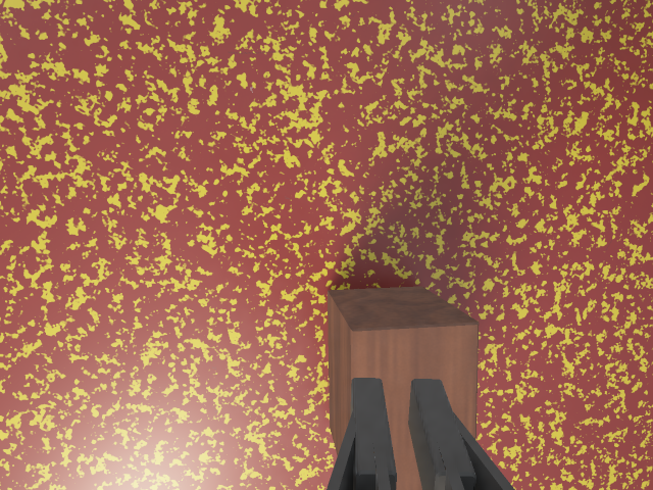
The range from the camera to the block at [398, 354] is 6 inches.
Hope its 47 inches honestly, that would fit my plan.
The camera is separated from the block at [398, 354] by 6 inches.
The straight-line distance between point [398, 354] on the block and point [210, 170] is 4.1 inches.
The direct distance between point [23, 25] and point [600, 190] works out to 9.8 inches.
